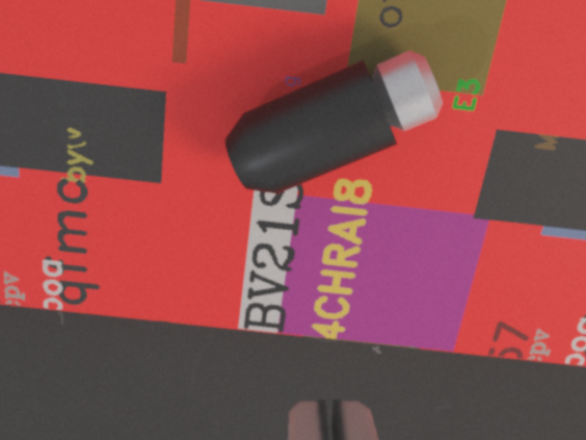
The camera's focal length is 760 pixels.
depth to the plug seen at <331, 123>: 18.3 cm
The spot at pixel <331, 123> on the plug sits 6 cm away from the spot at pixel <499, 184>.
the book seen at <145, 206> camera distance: 21.7 cm
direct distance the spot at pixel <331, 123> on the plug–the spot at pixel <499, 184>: 6 cm
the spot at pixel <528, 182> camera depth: 21.5 cm
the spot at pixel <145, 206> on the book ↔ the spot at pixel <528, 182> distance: 10.9 cm
